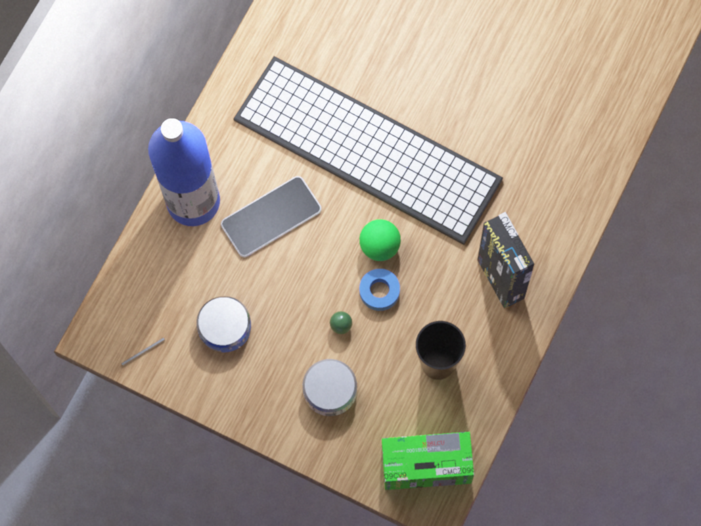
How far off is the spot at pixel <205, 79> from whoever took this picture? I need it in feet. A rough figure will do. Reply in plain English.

11 ft, roughly.

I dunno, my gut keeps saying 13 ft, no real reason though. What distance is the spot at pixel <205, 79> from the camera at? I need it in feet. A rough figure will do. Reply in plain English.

Maybe 11 ft.

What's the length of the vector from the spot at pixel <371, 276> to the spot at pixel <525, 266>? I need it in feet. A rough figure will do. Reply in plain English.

Estimated: 1 ft.

